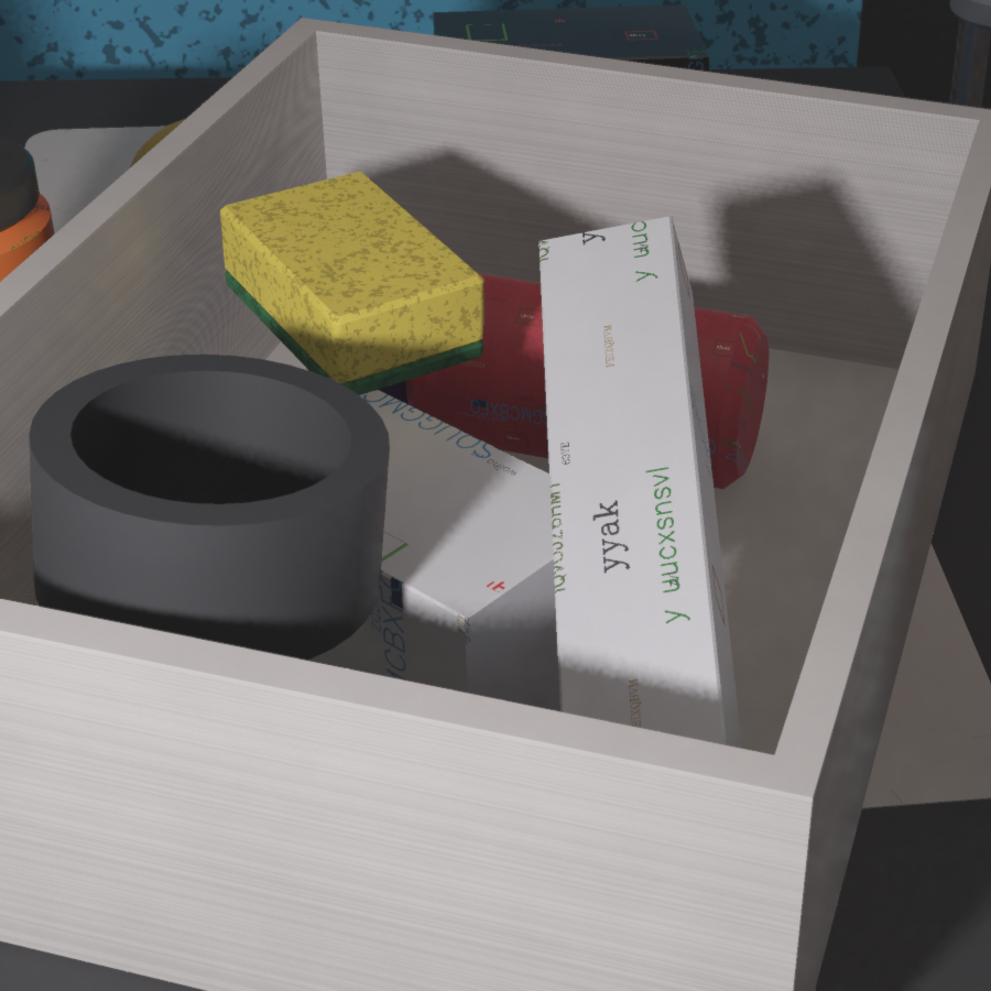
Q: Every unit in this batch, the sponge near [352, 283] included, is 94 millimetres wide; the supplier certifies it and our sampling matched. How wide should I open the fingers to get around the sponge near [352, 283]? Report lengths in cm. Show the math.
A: Physical size ~ 9.4 cm (given)
There's nothing to calculate: the width is 9.4 cm.
